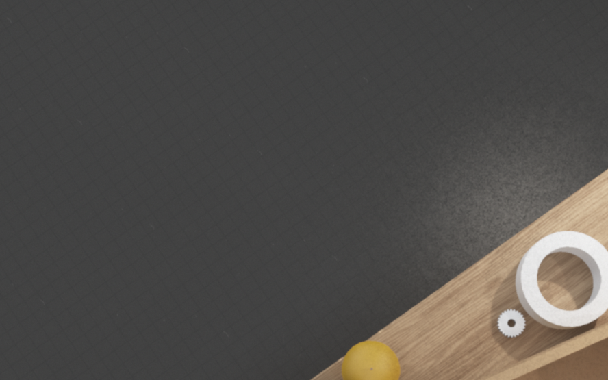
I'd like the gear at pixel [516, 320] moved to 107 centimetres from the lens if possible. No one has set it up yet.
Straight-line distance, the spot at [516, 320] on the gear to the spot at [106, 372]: 93 centimetres.
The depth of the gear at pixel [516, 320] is 159 centimetres.
